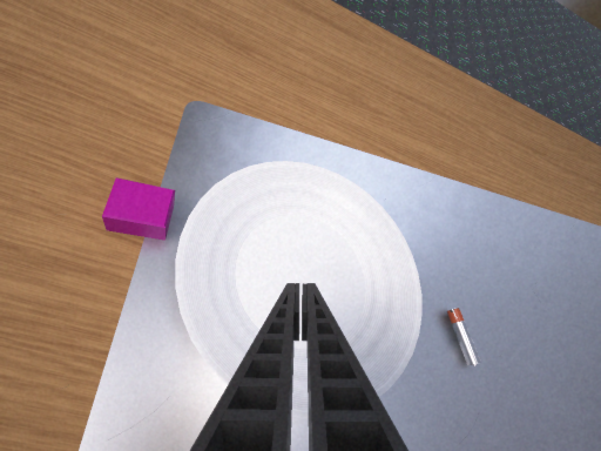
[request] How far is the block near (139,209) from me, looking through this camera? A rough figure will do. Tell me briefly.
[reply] 20 cm or so.
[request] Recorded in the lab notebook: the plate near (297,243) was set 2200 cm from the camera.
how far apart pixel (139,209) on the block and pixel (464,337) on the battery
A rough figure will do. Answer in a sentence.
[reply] It comes to 26 cm.
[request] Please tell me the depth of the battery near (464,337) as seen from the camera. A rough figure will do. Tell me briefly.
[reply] Depth: 26 cm.
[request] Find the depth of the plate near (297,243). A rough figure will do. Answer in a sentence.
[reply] That 2200 cm doesn't fit this picture. I'd estimate 25 cm.
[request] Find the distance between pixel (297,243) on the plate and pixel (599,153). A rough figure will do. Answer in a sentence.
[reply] My estimate is 60 cm.
